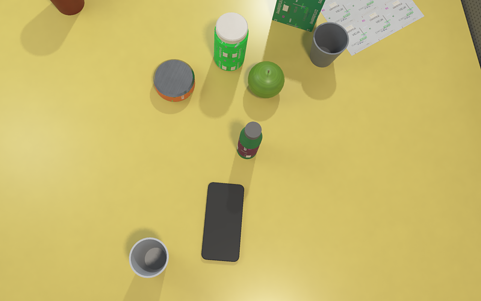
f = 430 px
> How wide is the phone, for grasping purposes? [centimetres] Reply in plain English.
The physical width of the phone comes out to 7.1cm.
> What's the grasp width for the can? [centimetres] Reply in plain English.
Edge to edge, the can spans 8.4cm.
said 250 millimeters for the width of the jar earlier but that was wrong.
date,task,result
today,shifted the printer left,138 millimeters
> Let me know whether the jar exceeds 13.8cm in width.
nope
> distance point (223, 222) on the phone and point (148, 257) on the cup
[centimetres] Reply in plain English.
The straight-line distance between point (223, 222) on the phone and point (148, 257) on the cup is 15.5cm.
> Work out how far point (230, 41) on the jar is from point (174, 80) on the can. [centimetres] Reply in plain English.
The distance from point (230, 41) on the jar to point (174, 80) on the can is 14.9cm.
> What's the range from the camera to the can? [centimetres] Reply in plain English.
Seen from the camera, the can lies at a depth of 88.7cm.
